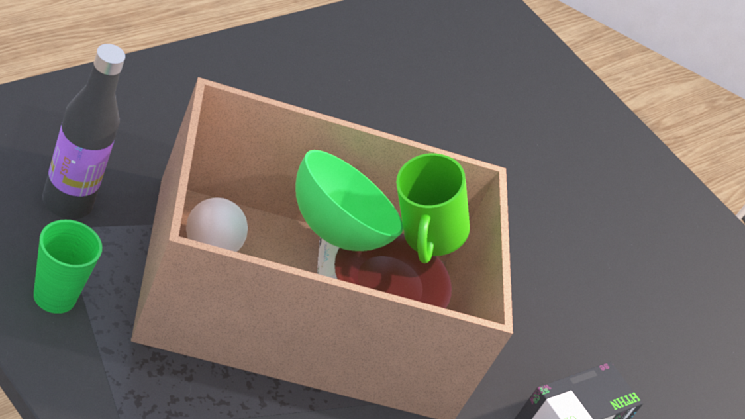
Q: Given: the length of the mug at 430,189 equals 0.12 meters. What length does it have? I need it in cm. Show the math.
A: Actual span: about 12.0 cm (from the question)
There's nothing to calculate: the length is 12.0 cm.
